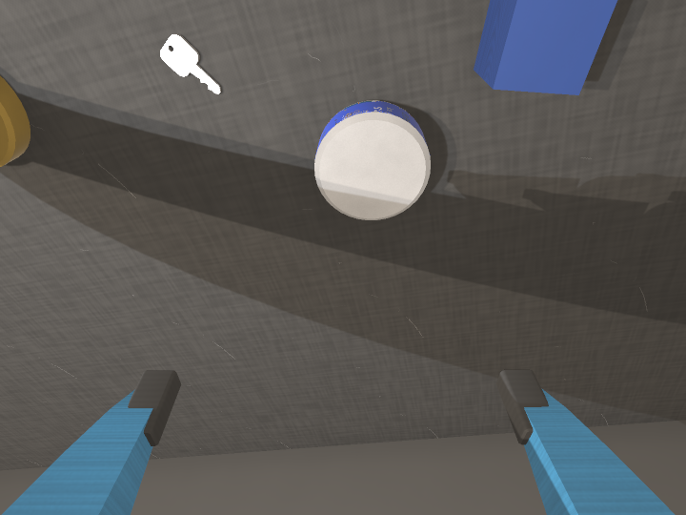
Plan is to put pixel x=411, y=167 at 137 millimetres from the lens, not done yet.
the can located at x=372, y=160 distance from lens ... 276 millimetres
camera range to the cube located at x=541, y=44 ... 214 millimetres
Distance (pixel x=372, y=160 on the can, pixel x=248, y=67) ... 110 millimetres
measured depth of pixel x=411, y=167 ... 278 millimetres
